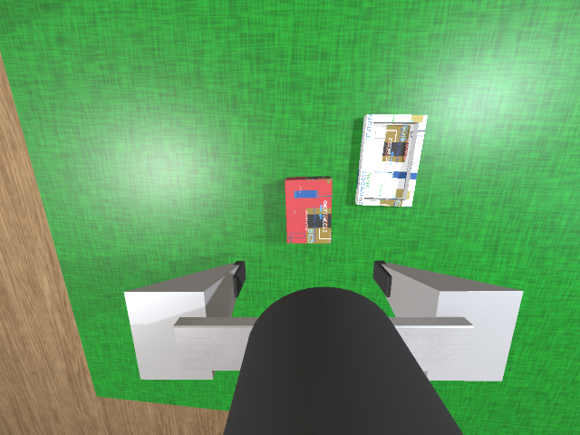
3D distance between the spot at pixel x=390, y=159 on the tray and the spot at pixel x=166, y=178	30.6 centimeters
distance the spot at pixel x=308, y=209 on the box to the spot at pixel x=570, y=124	32.1 centimeters
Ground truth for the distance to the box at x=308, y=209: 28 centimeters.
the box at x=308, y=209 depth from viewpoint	28 centimeters
